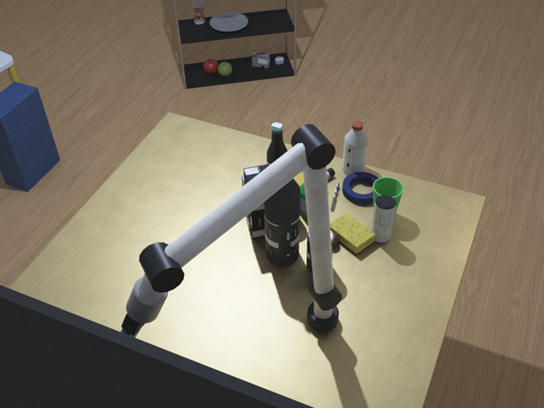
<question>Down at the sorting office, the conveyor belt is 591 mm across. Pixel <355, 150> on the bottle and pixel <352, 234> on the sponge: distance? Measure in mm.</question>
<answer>271 mm</answer>
